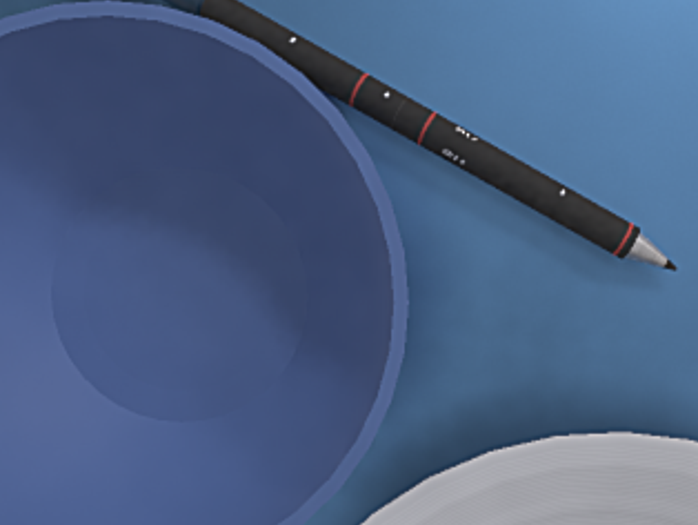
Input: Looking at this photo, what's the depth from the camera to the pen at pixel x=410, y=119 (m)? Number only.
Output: 0.193
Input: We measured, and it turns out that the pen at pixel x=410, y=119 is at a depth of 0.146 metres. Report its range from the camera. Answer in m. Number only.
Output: 0.146
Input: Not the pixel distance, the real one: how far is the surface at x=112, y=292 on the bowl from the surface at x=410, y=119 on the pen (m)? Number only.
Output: 0.065
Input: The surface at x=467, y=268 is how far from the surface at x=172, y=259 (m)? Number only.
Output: 0.056
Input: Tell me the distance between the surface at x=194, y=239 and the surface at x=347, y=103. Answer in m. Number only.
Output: 0.039
